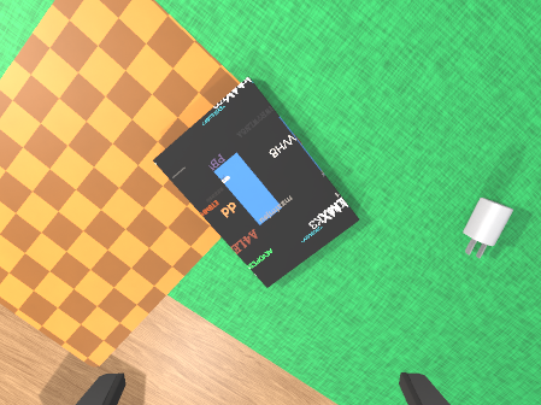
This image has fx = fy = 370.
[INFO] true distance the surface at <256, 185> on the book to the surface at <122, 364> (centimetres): 121.6
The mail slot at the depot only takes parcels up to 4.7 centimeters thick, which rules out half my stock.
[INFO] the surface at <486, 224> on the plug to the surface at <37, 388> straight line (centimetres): 157.3
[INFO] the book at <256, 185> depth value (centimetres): 38.8
